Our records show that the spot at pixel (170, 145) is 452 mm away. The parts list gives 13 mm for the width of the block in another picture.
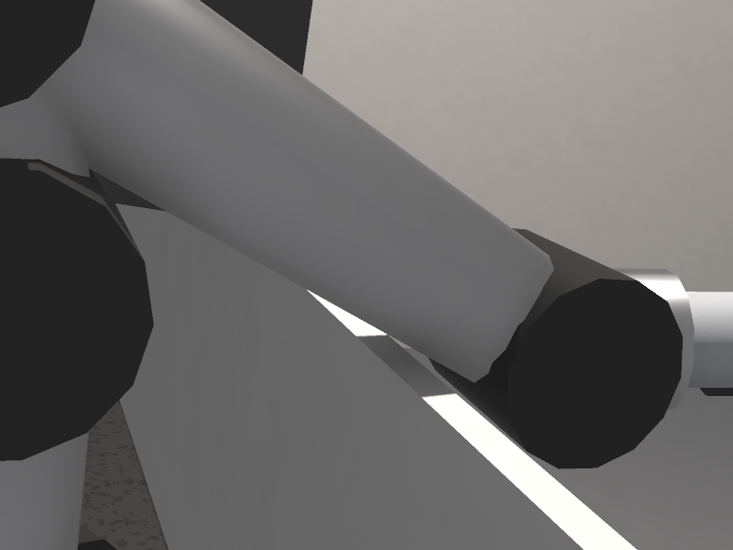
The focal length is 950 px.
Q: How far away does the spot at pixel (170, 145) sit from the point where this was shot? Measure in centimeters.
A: 45.2
